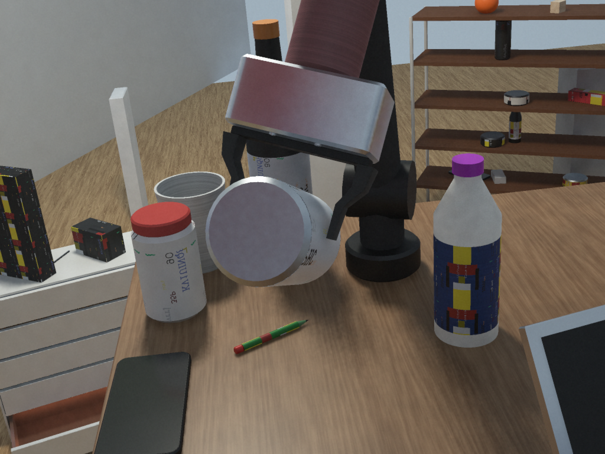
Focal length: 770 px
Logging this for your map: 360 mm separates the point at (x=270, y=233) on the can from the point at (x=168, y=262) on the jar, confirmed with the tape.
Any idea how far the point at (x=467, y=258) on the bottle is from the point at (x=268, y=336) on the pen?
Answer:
231 mm
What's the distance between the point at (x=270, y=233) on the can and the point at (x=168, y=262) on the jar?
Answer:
360 mm
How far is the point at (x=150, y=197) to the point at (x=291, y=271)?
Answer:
3058 mm
